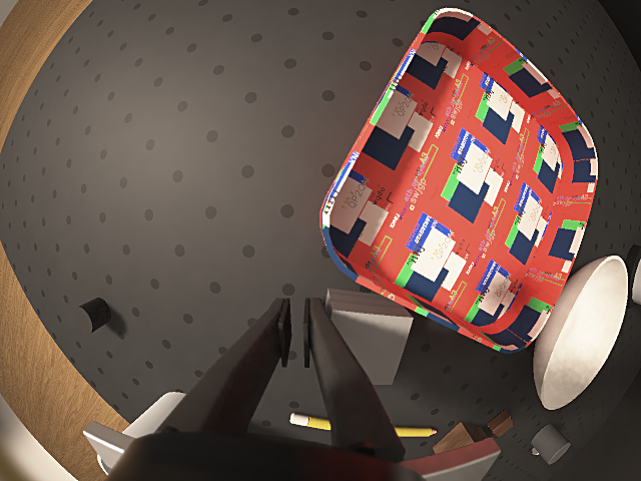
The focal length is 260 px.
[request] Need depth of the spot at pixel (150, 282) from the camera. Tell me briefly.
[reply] That's 15.6 cm.
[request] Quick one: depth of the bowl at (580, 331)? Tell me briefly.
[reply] The bowl at (580, 331) sits about 16.9 cm away.
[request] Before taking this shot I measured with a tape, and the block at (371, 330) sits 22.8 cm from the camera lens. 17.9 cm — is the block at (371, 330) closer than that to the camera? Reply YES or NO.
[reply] NO
